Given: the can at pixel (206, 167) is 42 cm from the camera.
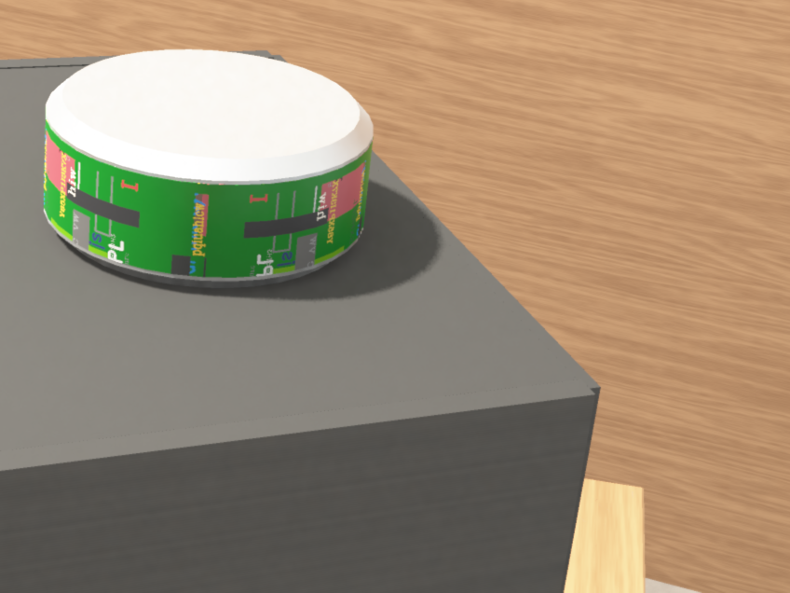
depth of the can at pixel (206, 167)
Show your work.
Depth ≈ 42.0 cm, as given
There's nothing to calculate: the depth is 42.0 cm.
